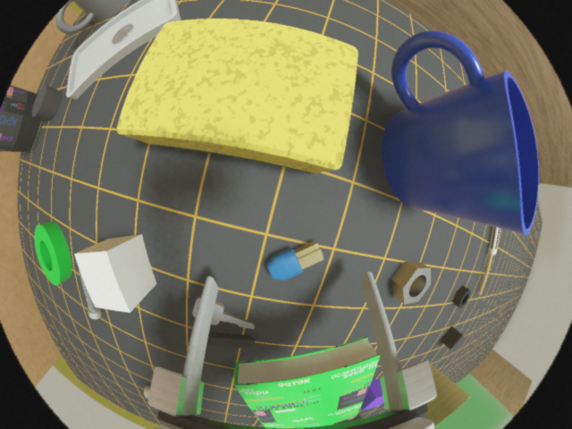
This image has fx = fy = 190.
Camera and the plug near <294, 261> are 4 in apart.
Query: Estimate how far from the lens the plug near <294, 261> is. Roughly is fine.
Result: The distance between the lens and the plug near <294, 261> is 4 in.
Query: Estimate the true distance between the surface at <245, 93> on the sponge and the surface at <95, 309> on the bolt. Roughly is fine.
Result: The 3D distance between the surface at <245, 93> on the sponge and the surface at <95, 309> on the bolt comes to 8 in.
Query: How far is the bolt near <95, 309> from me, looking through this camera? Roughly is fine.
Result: The z-distance from the camera to the bolt near <95, 309> is 4 in.
